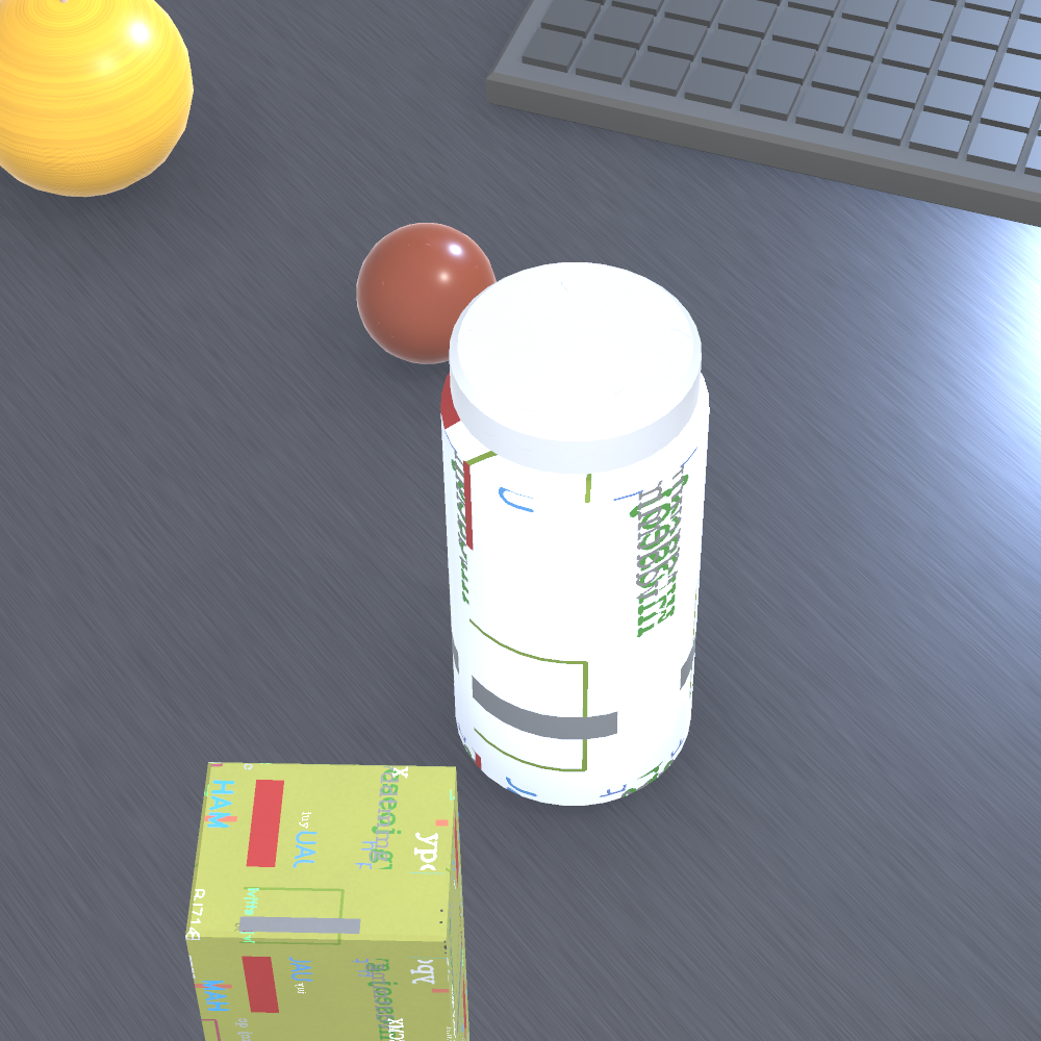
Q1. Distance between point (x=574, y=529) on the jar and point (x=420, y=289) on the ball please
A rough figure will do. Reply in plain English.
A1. From point (x=574, y=529) on the jar to point (x=420, y=289) on the ball it is 19 centimeters.

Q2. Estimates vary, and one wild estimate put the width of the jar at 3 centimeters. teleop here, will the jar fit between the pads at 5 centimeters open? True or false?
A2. False.

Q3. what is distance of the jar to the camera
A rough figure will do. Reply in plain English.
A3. The distance between the lens and the jar is 63 centimeters.

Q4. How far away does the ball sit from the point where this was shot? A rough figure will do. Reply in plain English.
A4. The distance from the camera to the ball is 80 centimeters.

